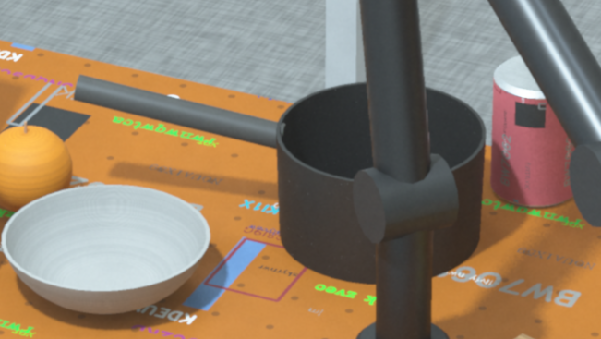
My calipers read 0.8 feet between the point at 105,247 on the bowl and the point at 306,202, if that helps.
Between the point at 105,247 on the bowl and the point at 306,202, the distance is 0.8 feet.
